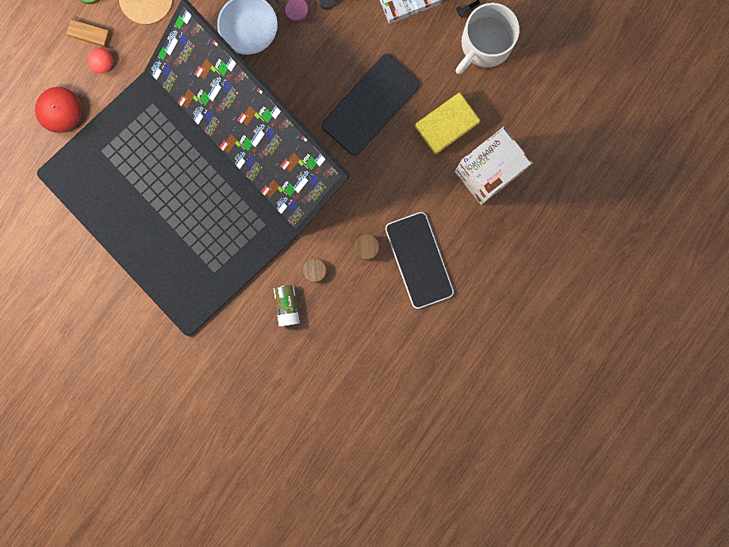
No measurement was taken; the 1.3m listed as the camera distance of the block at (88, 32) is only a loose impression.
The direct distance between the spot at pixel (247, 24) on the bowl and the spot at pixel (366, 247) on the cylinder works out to 0.4m.
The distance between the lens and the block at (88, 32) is 2.47m.
